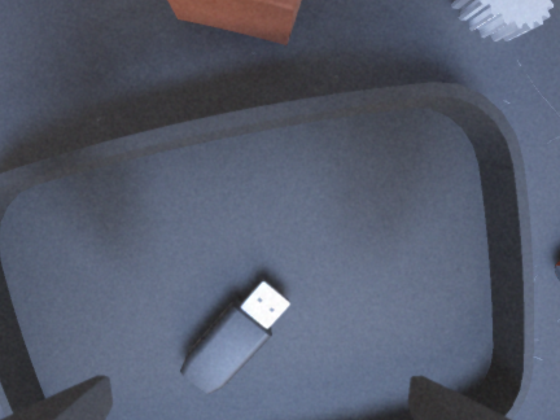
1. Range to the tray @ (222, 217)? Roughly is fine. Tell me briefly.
Looks like 15 cm.
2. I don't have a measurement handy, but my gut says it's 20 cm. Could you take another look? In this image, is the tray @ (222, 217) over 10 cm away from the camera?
Yes.
